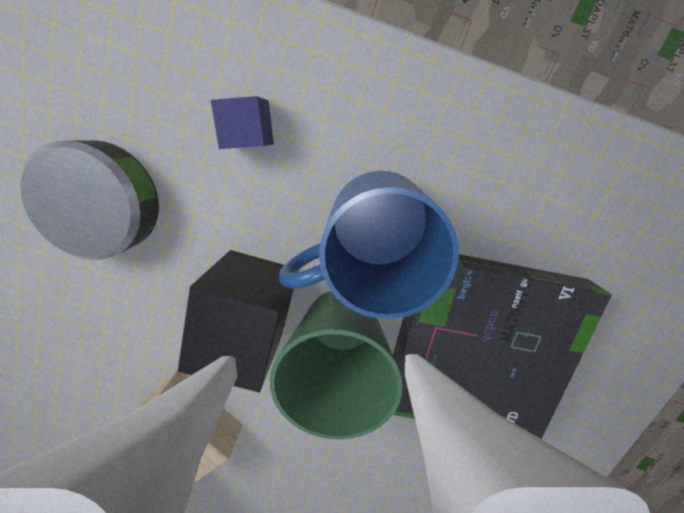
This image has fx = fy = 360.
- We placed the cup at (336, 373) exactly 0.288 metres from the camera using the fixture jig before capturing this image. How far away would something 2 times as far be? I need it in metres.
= 0.576
